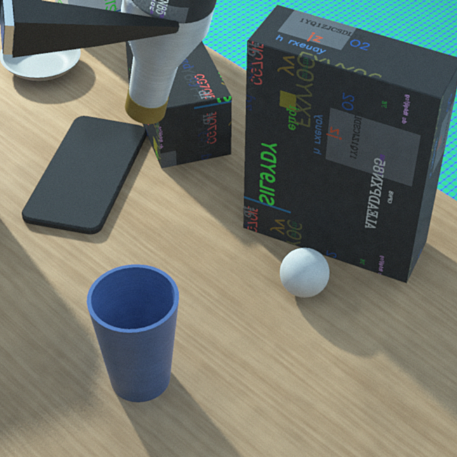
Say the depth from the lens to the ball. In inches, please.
34.3 inches
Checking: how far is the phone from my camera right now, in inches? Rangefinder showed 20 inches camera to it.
20 inches
